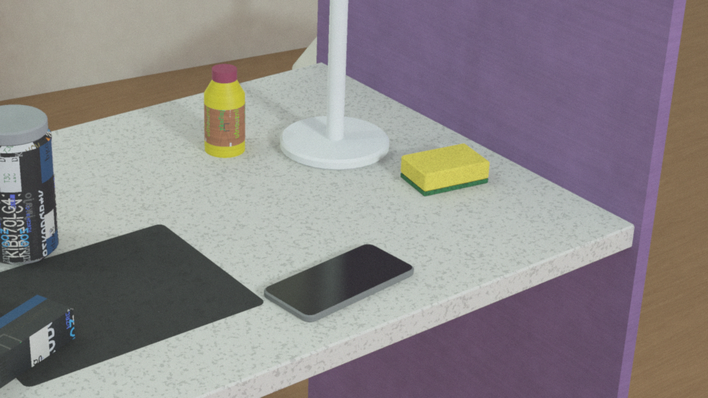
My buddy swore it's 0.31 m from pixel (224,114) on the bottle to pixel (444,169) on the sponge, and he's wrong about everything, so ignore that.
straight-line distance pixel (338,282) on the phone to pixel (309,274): 0.03 m.
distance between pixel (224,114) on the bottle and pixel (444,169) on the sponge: 0.27 m.
